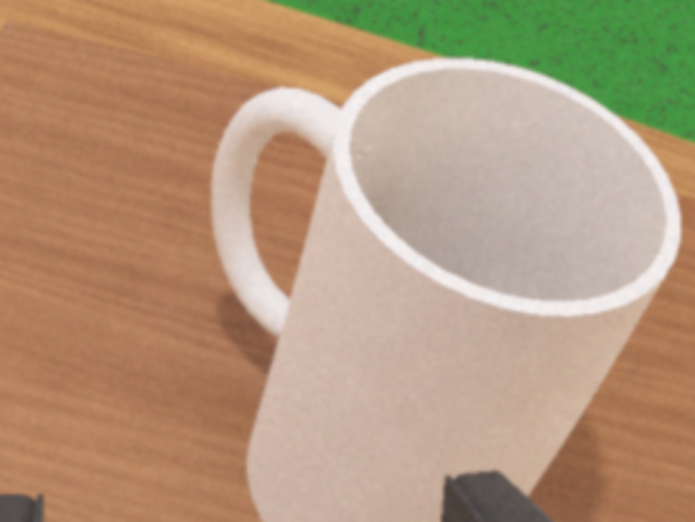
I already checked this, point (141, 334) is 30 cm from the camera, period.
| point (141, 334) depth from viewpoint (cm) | 30 |
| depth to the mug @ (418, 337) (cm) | 19.8 |
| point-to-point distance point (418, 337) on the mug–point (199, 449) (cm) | 10.2 |
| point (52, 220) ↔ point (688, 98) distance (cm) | 155.9 |
